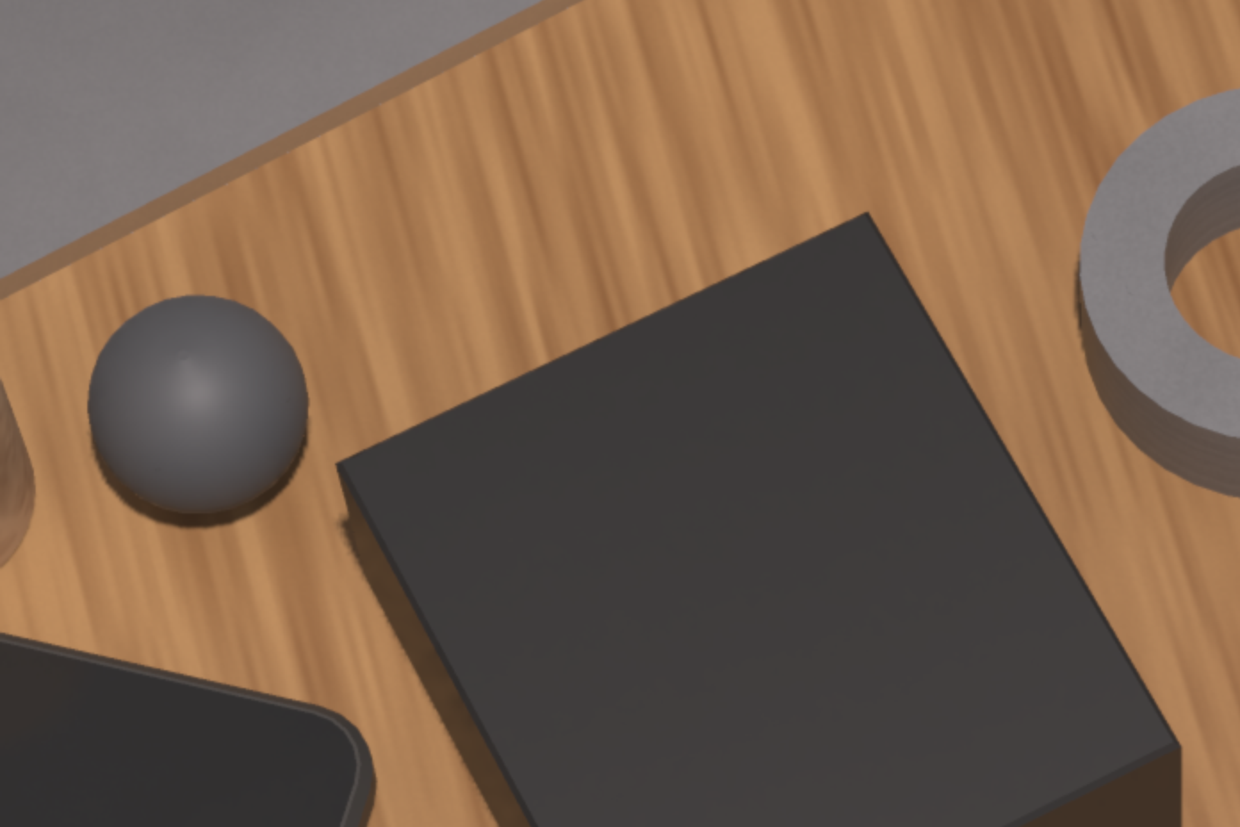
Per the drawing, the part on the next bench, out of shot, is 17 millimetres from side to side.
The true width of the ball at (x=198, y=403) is 29 millimetres.
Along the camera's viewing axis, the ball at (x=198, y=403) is 900 millimetres out.
